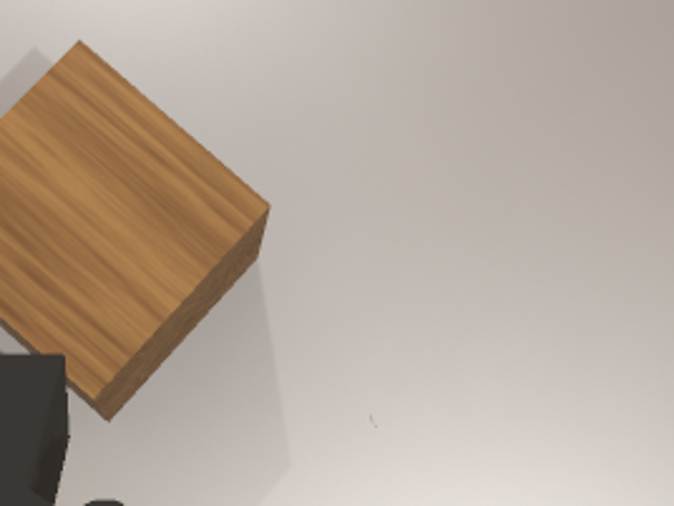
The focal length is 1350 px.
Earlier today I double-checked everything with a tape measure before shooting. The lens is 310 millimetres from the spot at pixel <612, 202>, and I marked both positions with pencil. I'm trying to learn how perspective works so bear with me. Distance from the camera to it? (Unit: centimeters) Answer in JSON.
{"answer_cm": 31}
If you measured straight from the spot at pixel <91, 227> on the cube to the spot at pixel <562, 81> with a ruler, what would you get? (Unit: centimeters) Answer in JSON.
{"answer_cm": 12.4}
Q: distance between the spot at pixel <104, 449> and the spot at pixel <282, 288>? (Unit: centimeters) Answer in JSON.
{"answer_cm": 5.2}
